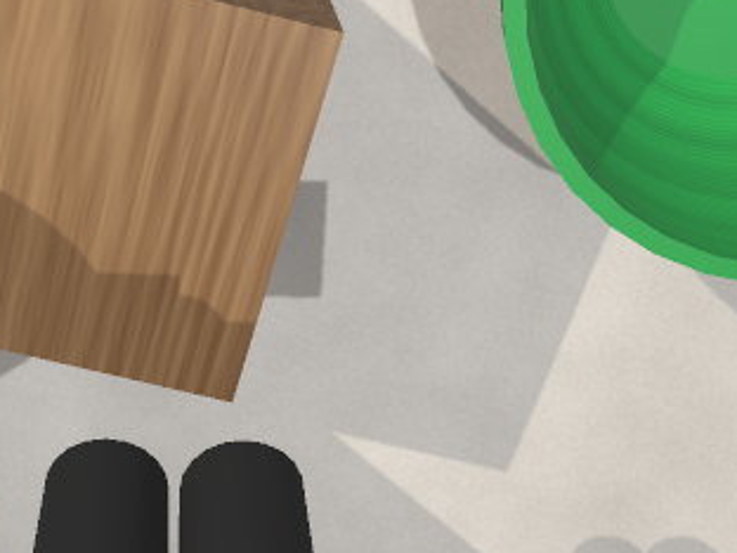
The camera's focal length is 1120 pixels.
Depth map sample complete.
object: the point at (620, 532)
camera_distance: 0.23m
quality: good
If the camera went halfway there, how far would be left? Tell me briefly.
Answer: Going by the figure you gave, it's 0.115m.
